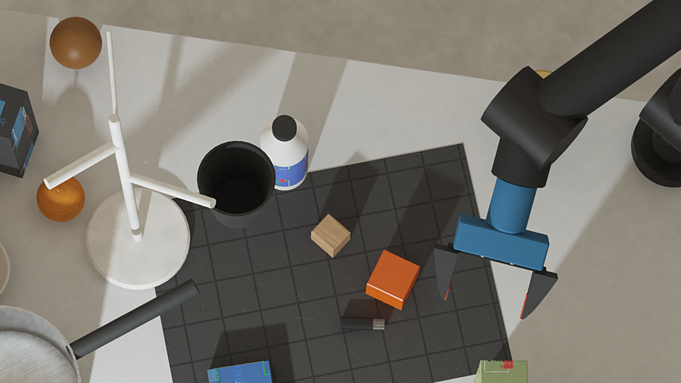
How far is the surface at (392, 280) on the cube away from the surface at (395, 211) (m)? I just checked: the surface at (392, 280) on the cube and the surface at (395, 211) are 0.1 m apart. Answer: 0.1 m
